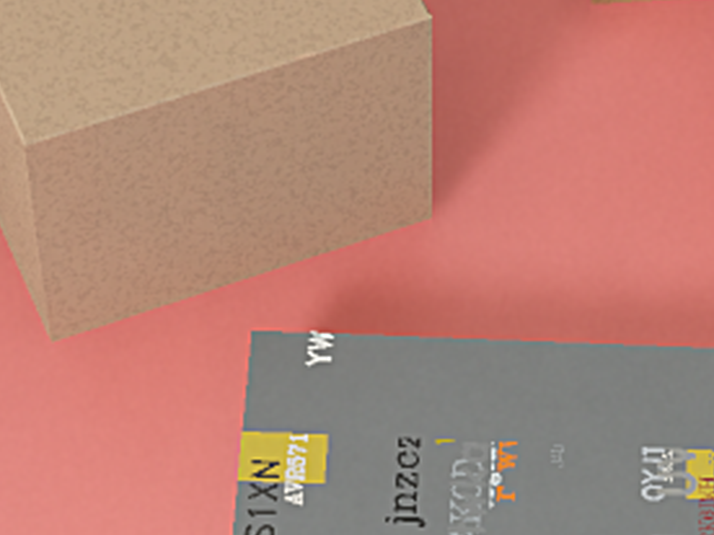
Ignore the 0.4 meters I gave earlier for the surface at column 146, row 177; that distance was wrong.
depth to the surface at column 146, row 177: 1.01 meters
